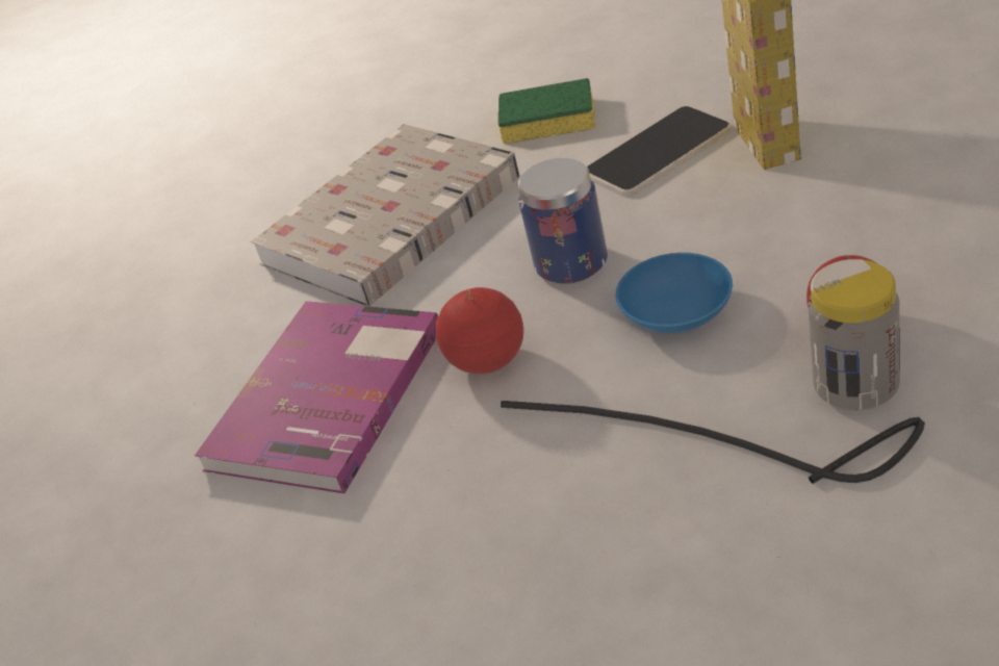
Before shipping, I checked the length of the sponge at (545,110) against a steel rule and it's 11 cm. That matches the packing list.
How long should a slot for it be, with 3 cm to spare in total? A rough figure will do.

14 cm

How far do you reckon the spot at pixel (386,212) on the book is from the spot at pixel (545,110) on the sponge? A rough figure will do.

around 24 cm

